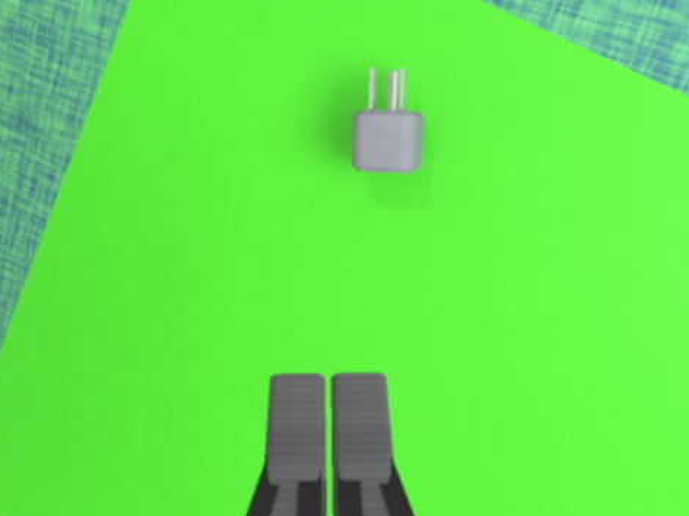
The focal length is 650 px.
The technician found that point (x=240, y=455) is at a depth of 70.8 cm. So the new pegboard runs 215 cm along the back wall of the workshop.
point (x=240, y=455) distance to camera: 70.8 cm
